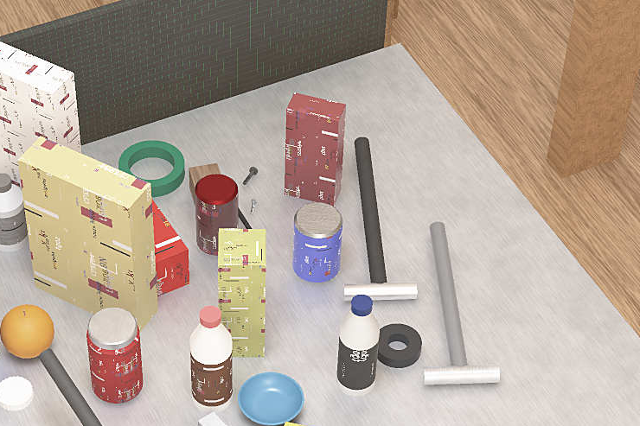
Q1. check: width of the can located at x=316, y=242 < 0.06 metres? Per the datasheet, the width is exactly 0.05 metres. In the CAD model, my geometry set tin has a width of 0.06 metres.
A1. yes

